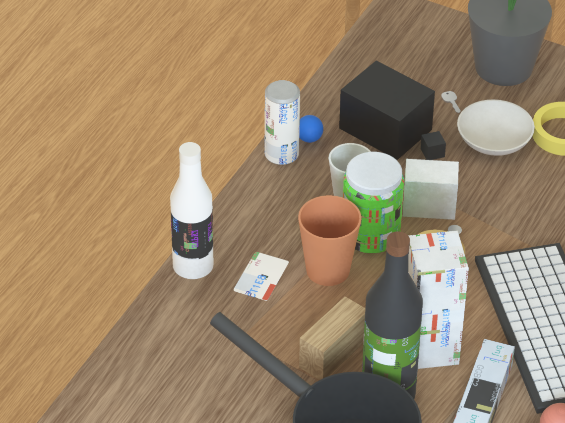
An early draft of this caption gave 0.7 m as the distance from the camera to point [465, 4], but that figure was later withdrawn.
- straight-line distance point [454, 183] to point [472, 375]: 0.35 m
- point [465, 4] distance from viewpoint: 4.67 m
